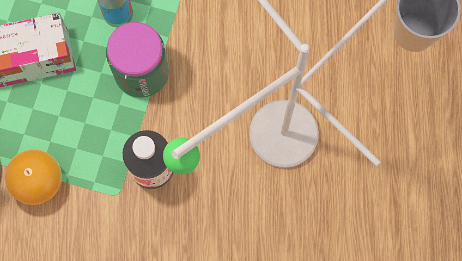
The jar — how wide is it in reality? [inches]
3.3 inches.
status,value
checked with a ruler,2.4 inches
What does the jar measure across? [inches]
2.4 inches.
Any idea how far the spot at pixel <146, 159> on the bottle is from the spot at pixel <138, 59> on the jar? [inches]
4.3 inches.
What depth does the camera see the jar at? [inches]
37.8 inches.
